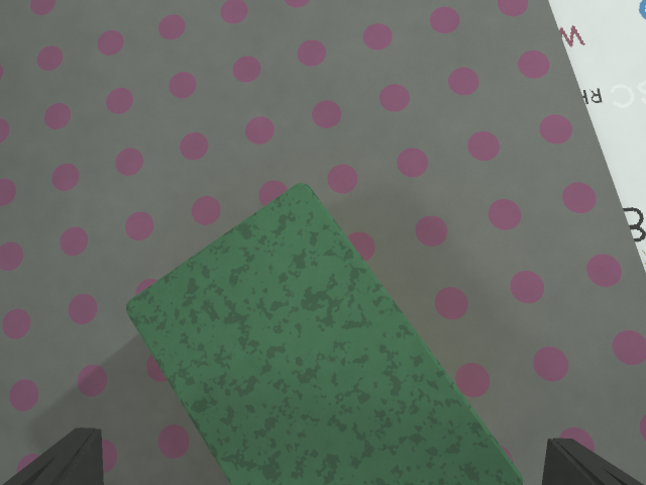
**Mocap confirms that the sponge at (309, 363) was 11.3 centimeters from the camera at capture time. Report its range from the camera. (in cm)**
11.3

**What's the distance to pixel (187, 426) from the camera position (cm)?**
14.6

